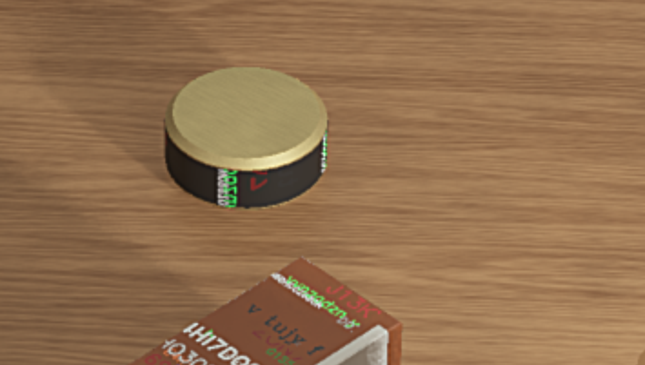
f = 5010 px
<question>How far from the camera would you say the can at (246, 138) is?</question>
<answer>2.6 metres, roughly.</answer>
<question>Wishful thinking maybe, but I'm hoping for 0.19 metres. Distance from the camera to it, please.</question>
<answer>The camera is 2.6 metres from the can at (246, 138).</answer>
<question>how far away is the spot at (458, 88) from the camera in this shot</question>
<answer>Looks like 2.69 metres.</answer>
